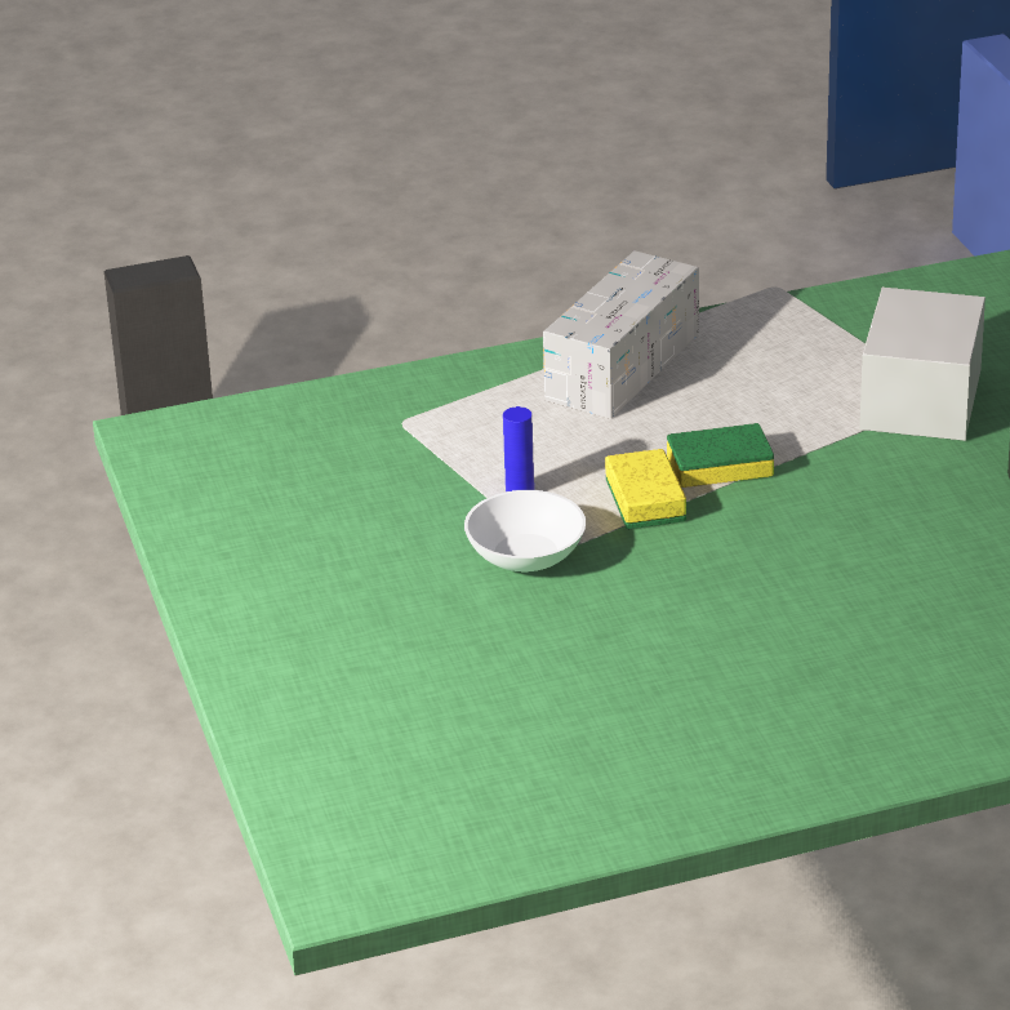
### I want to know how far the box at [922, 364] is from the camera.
The depth at the box at [922, 364] is 2.81 m.

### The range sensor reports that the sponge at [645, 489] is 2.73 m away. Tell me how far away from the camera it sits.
The sponge at [645, 489] is at a depth of 2.73 m.

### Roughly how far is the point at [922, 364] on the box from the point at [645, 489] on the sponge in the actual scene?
A straight line from the point at [922, 364] on the box to the point at [645, 489] on the sponge would be 0.3 m long.

